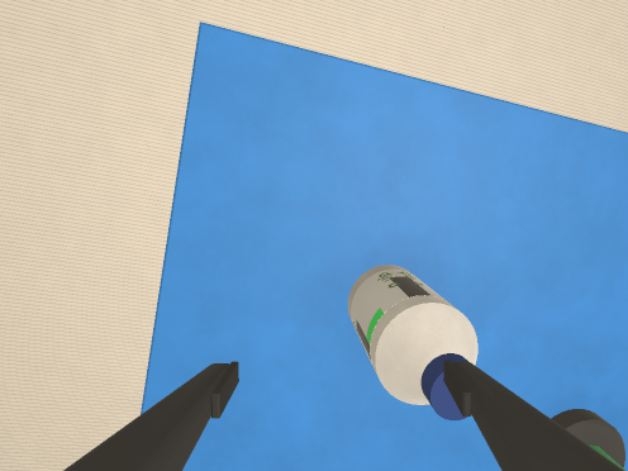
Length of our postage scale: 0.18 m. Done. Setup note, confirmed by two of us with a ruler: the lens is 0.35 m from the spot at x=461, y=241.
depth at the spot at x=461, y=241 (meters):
0.35
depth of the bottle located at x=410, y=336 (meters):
0.236
